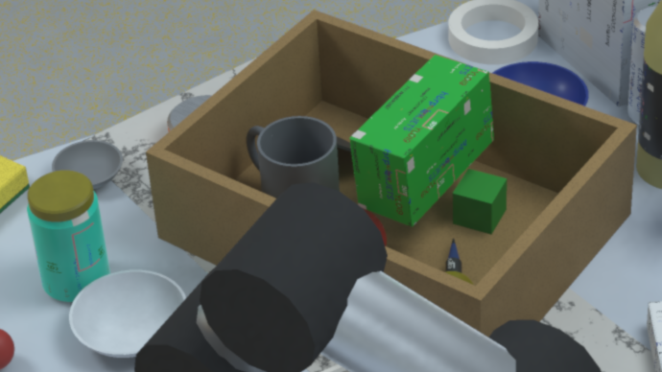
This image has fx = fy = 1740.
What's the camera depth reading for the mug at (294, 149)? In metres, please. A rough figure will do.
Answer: I'd say 1.9 m.
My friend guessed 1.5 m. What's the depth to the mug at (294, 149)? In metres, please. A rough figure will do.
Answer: Its depth is about 1.9 m.
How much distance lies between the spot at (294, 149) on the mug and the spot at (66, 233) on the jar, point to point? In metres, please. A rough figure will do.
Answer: Approximately 0.3 m.
